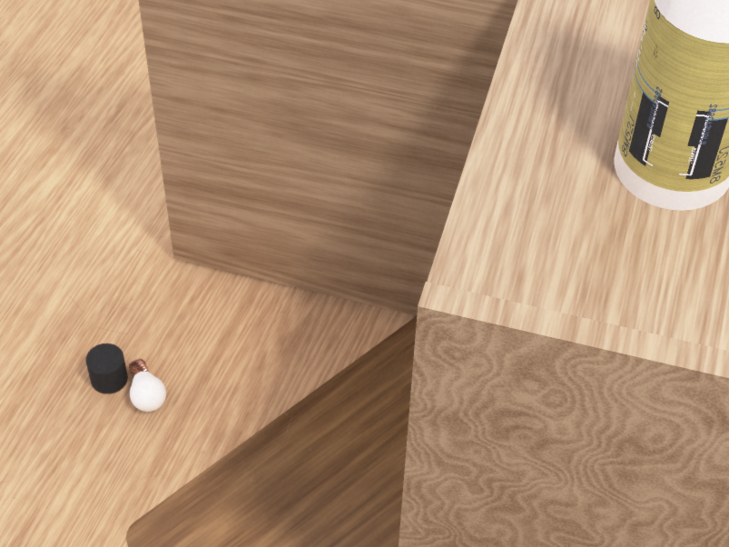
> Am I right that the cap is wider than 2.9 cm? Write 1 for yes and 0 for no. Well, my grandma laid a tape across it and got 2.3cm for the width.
0
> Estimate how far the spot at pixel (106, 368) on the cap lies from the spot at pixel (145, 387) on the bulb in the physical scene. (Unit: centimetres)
2.9
